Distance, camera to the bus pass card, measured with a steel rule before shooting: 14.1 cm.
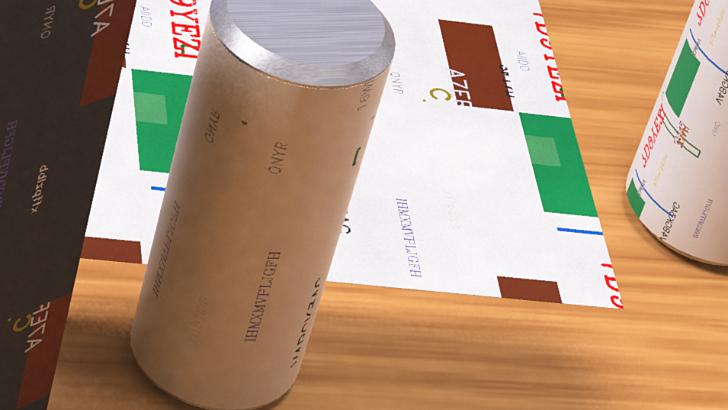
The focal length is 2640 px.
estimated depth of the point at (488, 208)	90.5 cm
